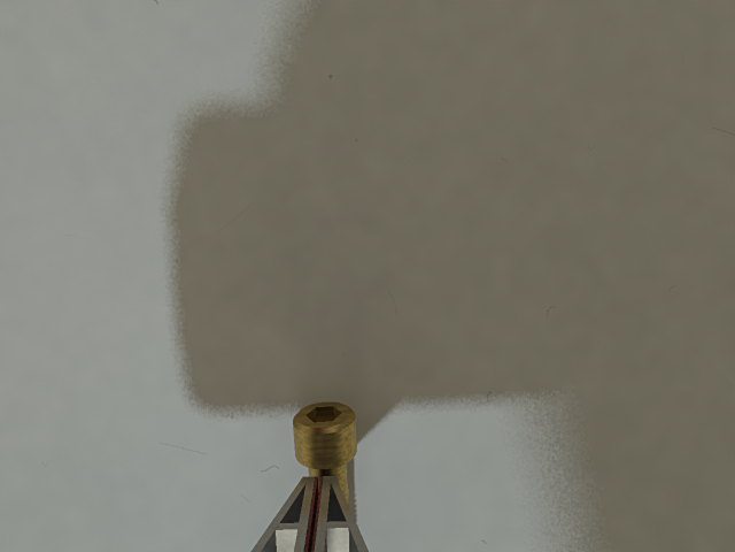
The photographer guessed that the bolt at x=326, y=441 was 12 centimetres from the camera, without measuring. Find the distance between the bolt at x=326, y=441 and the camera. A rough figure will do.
Around 10 centimetres.
